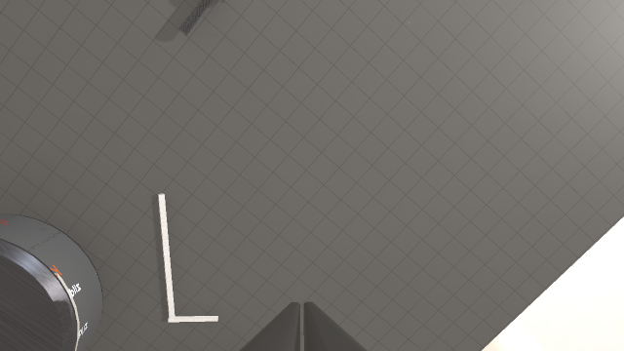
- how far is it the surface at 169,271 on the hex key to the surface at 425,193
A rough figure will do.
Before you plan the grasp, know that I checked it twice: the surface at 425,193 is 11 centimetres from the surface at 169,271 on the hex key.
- 11 centimetres
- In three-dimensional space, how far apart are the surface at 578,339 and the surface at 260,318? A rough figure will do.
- 109 centimetres
